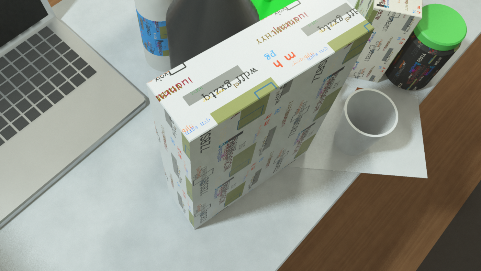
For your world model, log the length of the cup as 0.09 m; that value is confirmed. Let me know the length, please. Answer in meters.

0.09 m

